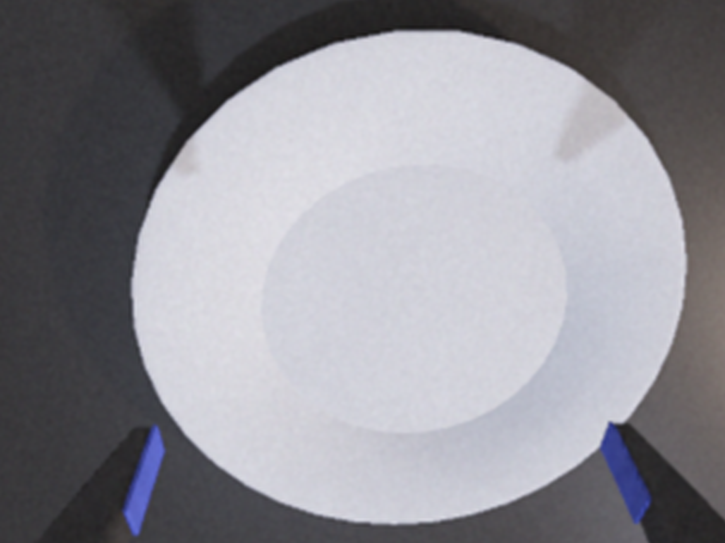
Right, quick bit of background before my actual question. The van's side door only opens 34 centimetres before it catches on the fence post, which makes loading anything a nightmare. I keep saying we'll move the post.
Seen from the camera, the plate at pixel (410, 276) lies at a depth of 18.9 centimetres.
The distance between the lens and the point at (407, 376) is 20.8 centimetres.
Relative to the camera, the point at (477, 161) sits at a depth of 17 centimetres.
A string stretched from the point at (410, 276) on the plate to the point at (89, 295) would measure 11.8 centimetres.
